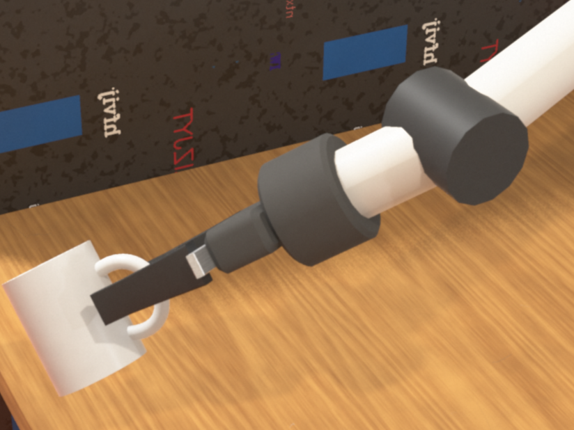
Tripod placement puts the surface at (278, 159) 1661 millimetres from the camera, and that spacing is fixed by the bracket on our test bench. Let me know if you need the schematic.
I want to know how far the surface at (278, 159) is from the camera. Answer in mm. 1661 millimetres.
